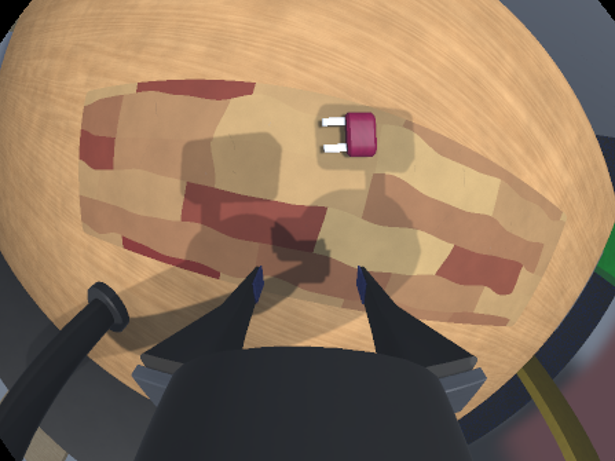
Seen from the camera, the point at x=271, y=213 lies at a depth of 210 mm.
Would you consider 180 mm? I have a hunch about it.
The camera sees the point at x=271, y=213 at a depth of 210 mm.
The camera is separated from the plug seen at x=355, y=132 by 165 mm.
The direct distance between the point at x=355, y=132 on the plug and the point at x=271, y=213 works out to 103 mm.
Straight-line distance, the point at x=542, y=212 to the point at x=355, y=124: 276 mm.
